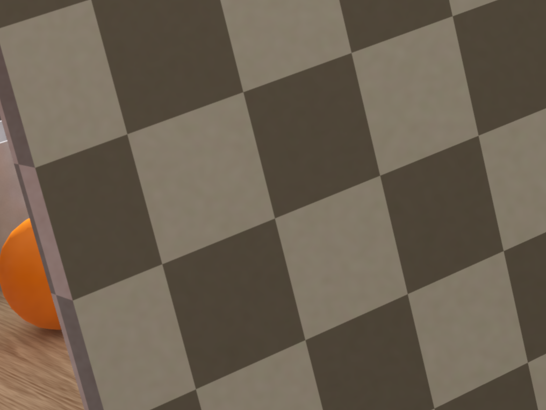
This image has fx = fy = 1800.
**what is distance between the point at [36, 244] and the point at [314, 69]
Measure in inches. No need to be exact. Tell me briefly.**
Straight line: 16 inches.

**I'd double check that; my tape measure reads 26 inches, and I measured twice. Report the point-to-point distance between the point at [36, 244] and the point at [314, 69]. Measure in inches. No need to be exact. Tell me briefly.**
It comes to 26 inches.

